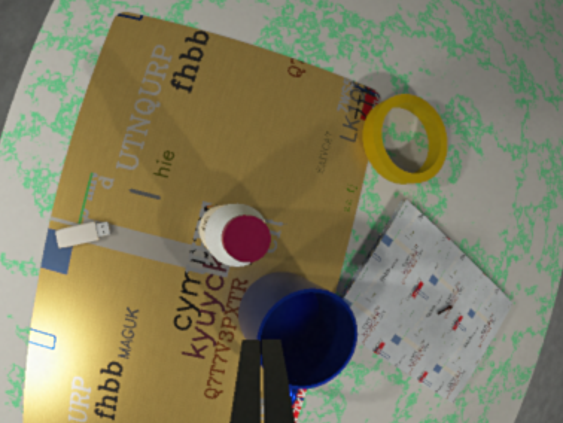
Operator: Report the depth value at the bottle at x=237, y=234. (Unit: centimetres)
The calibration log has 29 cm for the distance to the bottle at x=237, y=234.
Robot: 29 centimetres from the camera.
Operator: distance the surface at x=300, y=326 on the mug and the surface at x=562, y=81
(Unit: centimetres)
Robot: I get 66.4 centimetres.
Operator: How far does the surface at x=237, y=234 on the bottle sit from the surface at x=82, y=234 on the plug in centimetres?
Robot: 21.3 centimetres
